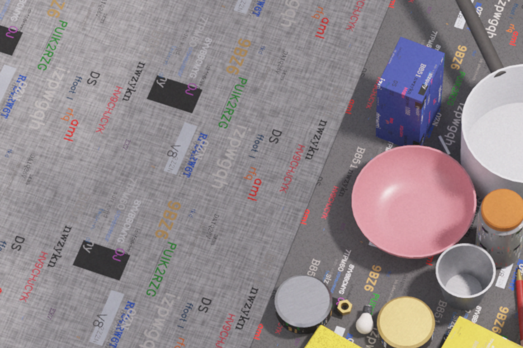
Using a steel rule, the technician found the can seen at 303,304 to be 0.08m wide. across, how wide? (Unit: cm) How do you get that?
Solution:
True size ≈ 8.0 cm, as given
No estimate is needed, so the answer is 8.0 cm.
